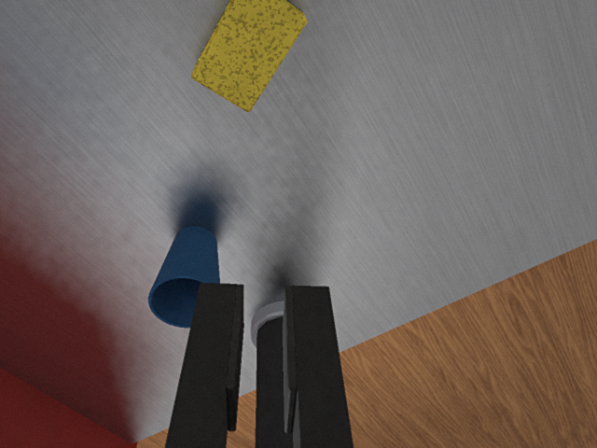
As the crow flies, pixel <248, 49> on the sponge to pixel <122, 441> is 0.67 m.
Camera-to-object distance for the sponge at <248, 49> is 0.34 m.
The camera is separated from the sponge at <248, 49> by 0.34 m.
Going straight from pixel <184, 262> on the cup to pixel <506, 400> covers 2.23 m.
